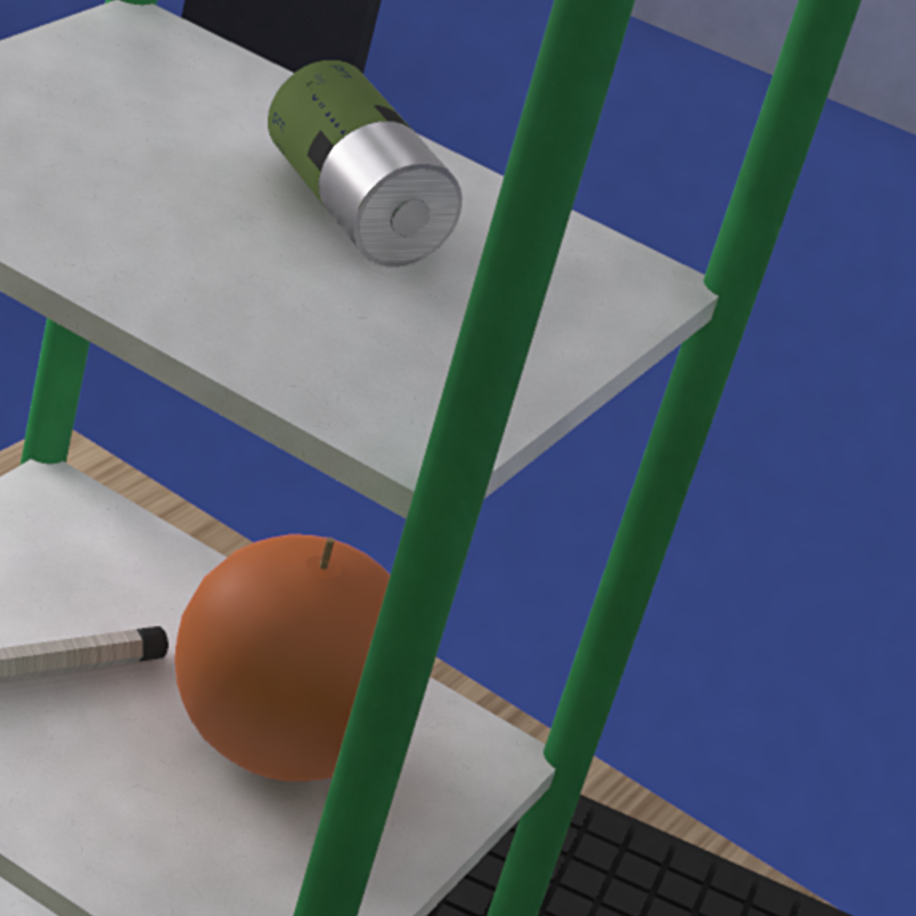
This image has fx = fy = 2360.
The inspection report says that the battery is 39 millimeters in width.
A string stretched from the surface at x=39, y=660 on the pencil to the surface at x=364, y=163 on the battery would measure 257 millimeters.
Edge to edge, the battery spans 39 millimeters.
